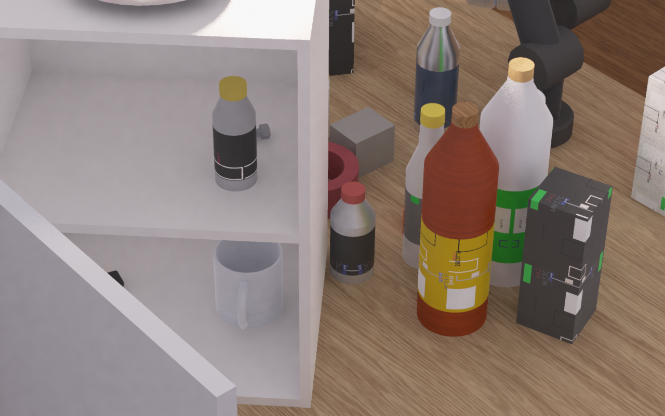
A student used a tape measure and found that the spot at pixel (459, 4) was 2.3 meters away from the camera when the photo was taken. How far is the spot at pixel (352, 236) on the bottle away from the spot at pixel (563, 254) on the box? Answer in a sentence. It comes to 0.2 meters.
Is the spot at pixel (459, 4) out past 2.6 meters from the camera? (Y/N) N.
